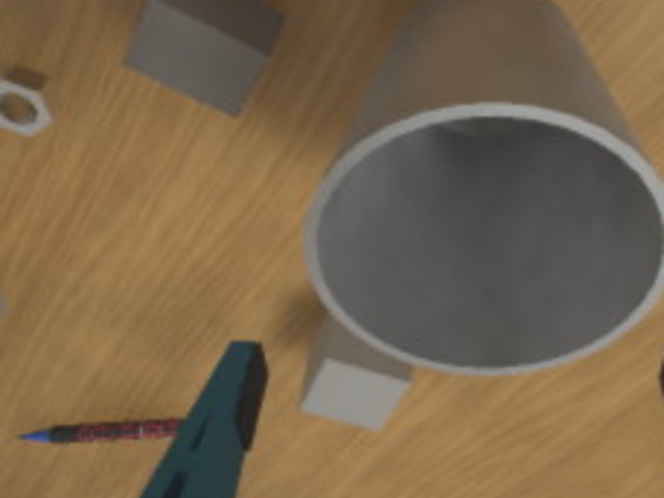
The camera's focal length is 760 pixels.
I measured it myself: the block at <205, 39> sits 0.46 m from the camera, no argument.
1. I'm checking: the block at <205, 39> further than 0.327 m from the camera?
yes
